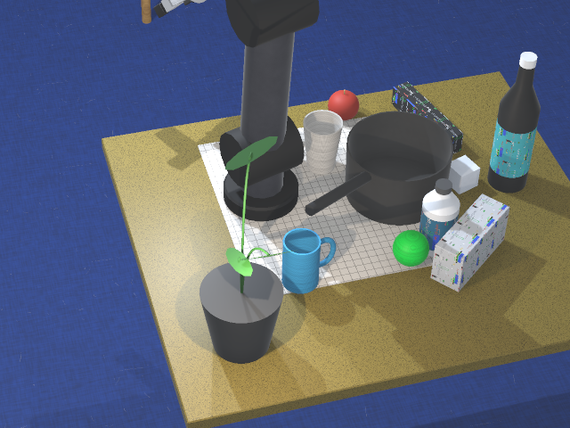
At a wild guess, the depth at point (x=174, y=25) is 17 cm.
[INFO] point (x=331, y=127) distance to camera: 276 cm
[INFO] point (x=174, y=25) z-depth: 434 cm
